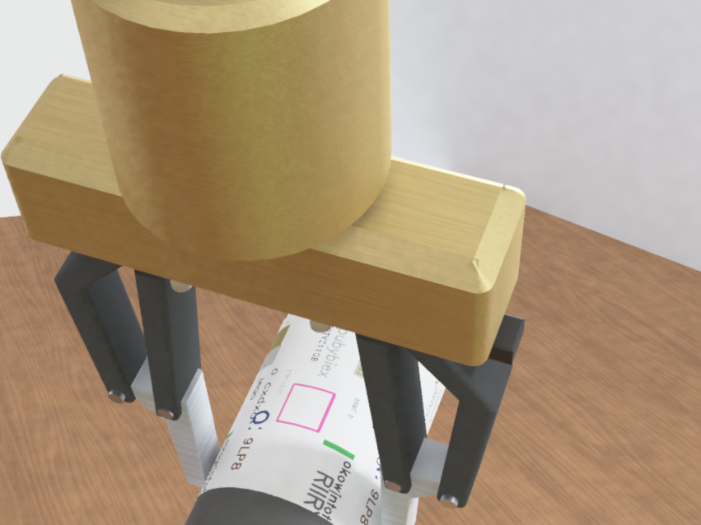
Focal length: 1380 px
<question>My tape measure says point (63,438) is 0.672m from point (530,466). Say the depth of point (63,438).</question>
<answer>about 1.985m</answer>
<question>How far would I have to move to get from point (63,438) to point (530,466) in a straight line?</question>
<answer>0.672m</answer>
